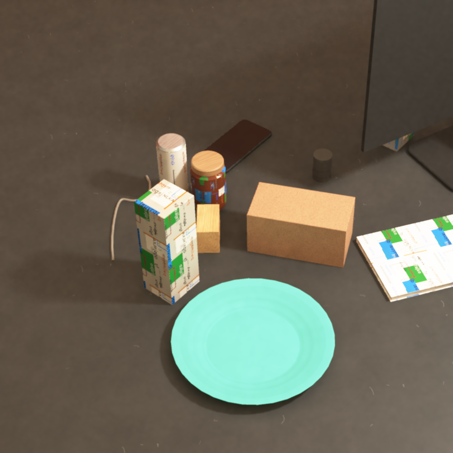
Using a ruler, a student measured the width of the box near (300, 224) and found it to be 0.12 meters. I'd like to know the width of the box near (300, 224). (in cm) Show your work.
Physical span: about 12.0 cm (as stated)
So the width is 12.0 cm.
